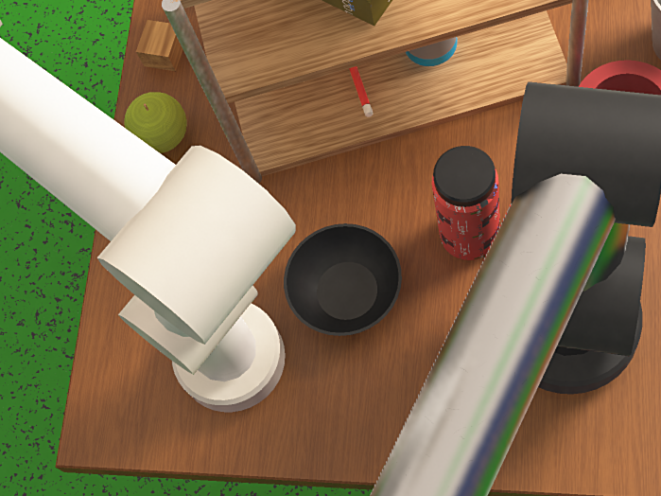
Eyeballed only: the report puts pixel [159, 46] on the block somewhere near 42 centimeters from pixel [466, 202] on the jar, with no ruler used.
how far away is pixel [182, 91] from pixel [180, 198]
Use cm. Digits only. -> 63.9
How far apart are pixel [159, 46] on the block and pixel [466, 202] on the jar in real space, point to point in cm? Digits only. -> 42.8
